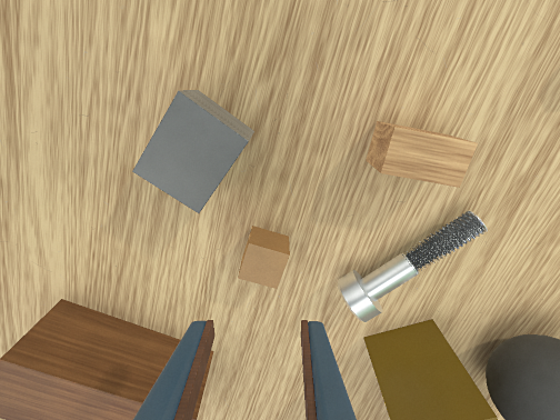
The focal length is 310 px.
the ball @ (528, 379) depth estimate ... 7 inches
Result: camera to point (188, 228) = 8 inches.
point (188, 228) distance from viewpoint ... 8 inches
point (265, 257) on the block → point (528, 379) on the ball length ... 7 inches
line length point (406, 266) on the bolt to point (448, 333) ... 4 inches
